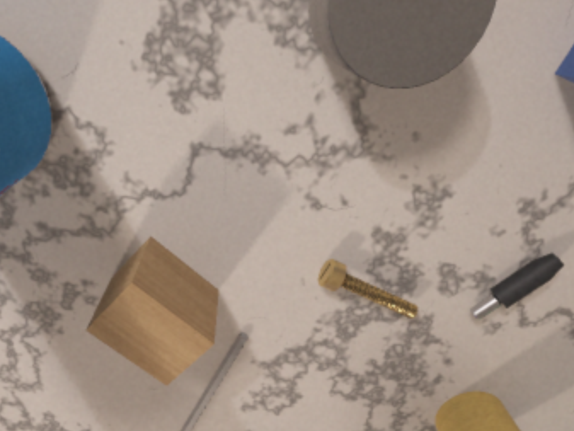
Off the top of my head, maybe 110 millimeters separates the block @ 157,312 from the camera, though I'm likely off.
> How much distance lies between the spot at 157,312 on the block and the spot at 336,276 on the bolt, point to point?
roughly 67 millimeters
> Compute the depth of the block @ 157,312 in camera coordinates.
roughly 150 millimeters
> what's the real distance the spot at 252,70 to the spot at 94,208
roughly 75 millimeters
